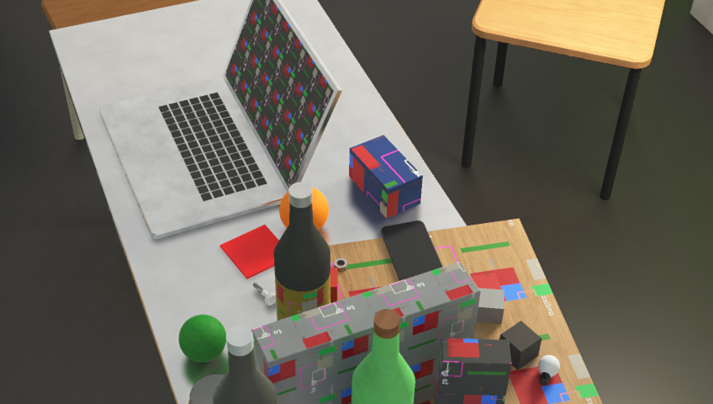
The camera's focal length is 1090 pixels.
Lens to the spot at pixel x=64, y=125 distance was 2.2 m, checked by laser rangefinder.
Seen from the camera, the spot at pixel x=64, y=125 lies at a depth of 2.2 m.
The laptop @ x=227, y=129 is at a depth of 1.4 m.
